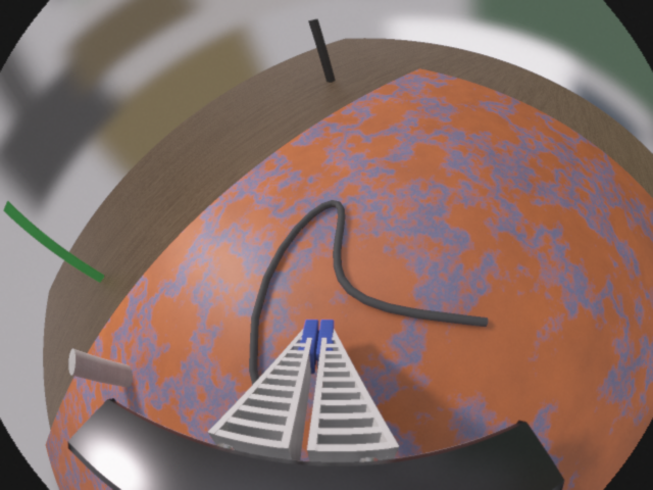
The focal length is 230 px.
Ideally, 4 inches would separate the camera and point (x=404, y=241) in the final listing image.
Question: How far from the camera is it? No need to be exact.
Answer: 6 inches

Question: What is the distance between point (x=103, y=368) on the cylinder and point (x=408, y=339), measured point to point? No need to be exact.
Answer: 10 inches

